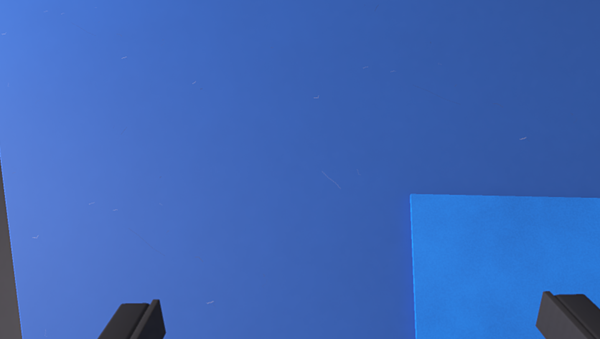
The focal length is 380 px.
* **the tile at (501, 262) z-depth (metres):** 0.18
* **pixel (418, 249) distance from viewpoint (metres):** 0.188
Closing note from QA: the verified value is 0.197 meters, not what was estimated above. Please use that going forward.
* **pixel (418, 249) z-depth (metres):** 0.197
